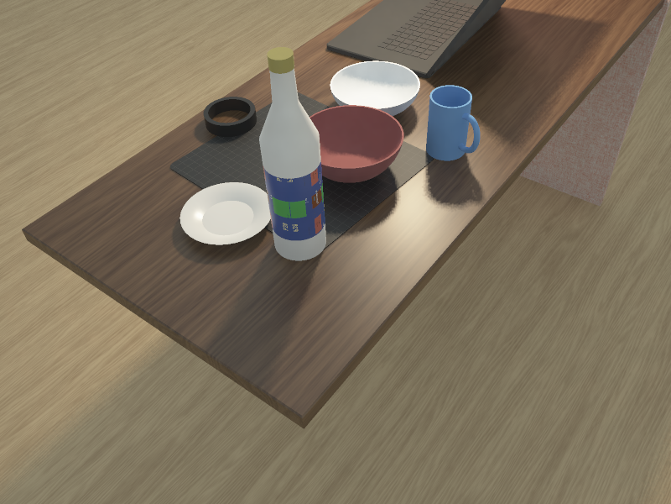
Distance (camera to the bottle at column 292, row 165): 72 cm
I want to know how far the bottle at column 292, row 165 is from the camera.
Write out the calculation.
Distance ~ 72.0 cm (given)
No estimate is needed, so the answer is 72.0 cm.
